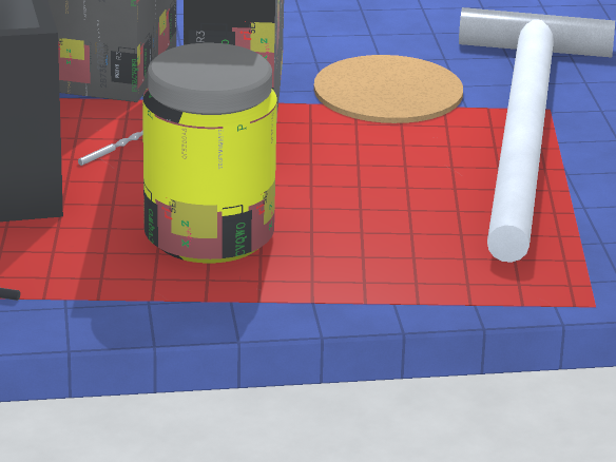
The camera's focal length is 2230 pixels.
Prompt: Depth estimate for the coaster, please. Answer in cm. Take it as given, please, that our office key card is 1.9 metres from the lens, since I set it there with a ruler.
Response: roughly 152 cm

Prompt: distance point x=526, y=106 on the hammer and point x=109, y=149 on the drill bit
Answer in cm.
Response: roughly 27 cm

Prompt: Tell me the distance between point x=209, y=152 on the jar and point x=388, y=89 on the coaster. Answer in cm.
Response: roughly 28 cm

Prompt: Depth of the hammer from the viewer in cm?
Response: roughly 146 cm

